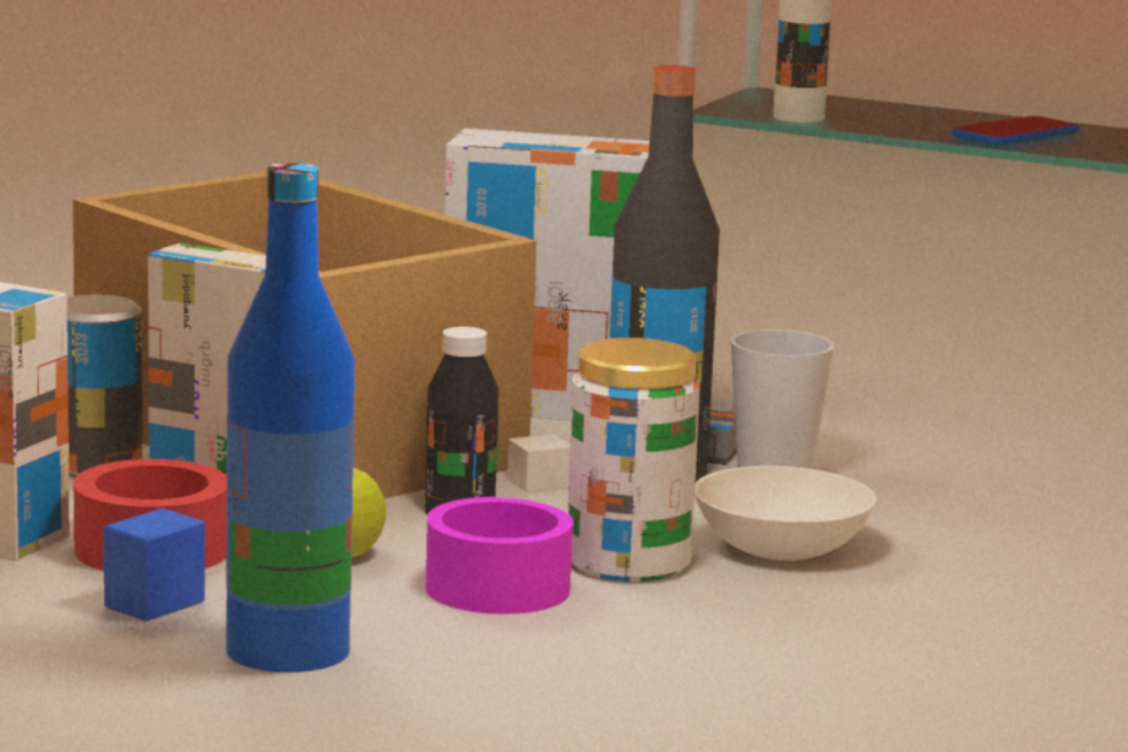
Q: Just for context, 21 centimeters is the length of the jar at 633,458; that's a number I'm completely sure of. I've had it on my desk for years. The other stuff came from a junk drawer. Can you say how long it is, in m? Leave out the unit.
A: 0.21
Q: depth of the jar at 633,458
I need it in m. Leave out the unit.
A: 2.57
